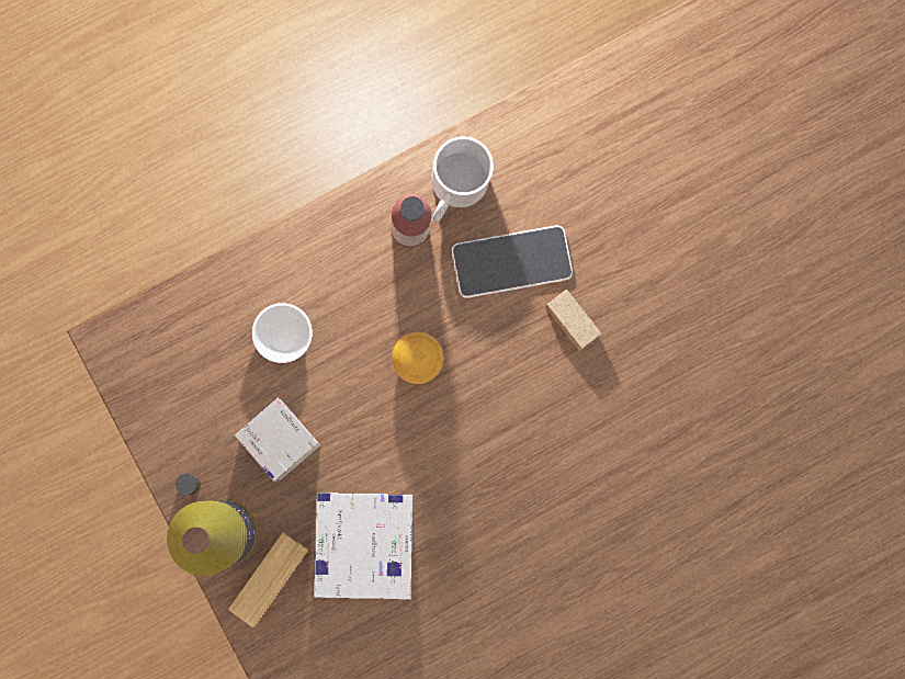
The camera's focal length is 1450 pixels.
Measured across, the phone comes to 8 cm.
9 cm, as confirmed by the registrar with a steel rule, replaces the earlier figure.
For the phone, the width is 9 cm.
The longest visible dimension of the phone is 19 cm.
